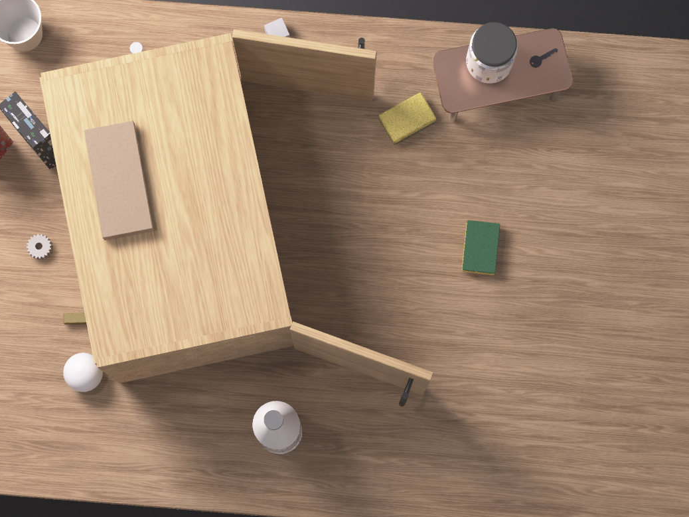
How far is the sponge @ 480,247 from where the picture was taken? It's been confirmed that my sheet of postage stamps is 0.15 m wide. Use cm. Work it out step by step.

Physical size ≈ 5.8 cm
Opposite edges: (464, 246), (497, 249)
Size in pixels = √((497 - 464)² + (249 - 246)²) = 33 px
Focal length ≈ 1790 px
Distance from the camera = focal length × physical size / size in pixels = 1790 × 5.8 / 33 = 314.6 cm
